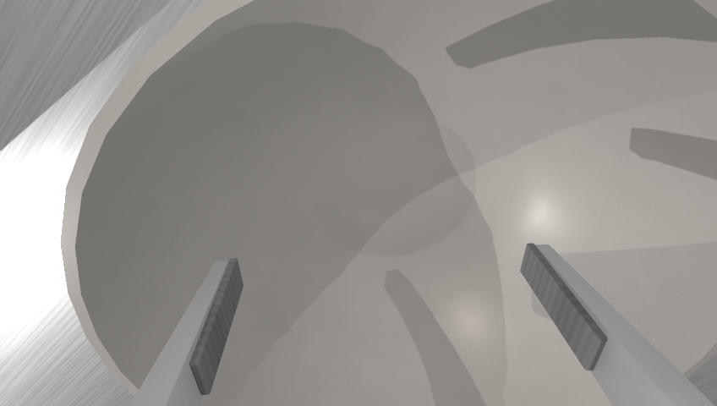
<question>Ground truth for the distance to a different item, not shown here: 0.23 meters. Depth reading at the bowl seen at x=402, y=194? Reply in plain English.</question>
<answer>The z-distance from the camera to the bowl seen at x=402, y=194 is 0.17 meters.</answer>
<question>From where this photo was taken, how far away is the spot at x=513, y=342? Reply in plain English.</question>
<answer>Seen from the camera, the spot at x=513, y=342 lies at a depth of 0.17 meters.</answer>
